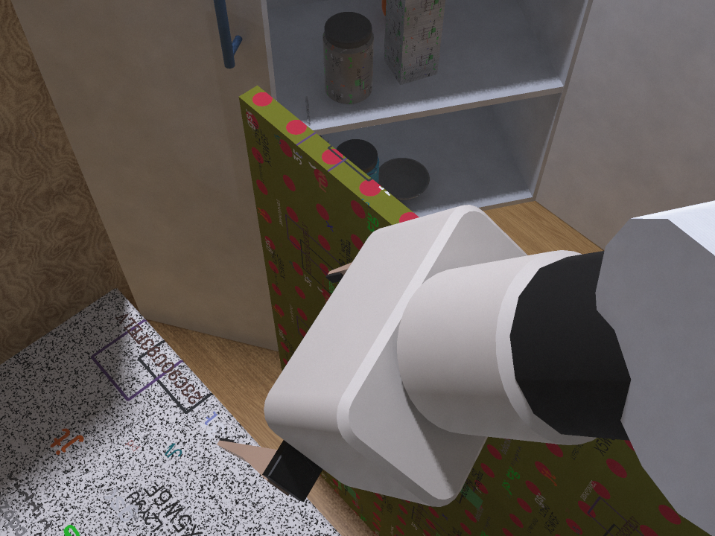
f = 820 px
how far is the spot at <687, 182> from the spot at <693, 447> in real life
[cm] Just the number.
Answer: 121
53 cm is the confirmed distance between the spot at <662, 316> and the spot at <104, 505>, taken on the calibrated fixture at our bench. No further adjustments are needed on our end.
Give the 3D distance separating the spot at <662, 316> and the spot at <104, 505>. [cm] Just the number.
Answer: 53
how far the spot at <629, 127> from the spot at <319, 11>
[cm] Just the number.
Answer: 59
